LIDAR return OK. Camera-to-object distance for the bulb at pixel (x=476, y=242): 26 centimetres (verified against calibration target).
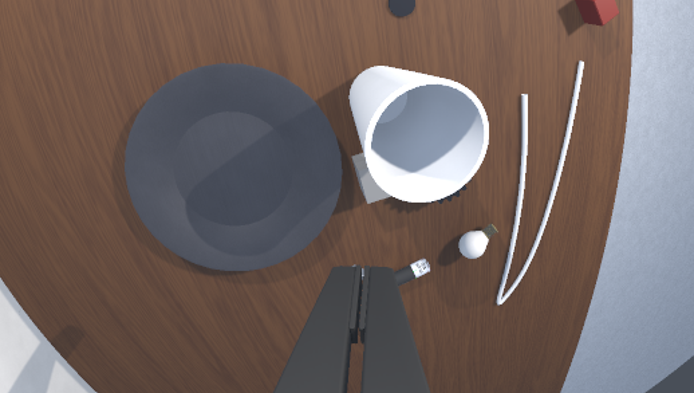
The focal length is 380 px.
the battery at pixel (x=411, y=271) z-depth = 27 centimetres.
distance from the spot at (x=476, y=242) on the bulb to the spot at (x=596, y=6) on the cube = 19 centimetres.
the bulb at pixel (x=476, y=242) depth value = 26 centimetres.
